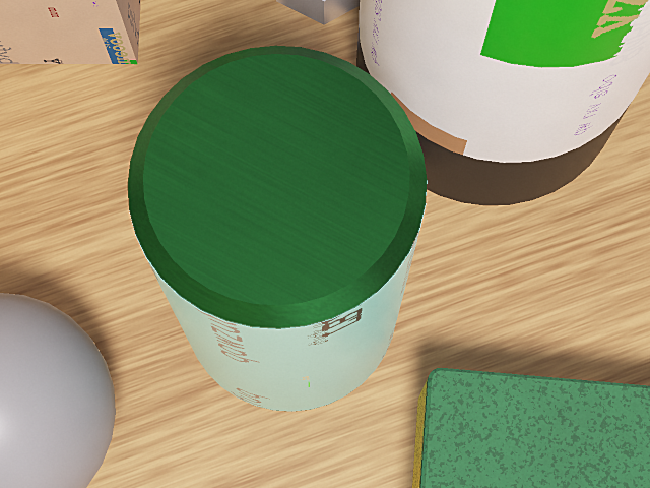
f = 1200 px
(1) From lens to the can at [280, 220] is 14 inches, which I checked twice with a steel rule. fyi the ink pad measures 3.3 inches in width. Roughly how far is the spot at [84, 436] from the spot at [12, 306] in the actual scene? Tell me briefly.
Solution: As the crow flies, the spot at [84, 436] to the spot at [12, 306] is 2.2 inches.
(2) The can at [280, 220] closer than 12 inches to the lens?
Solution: No.
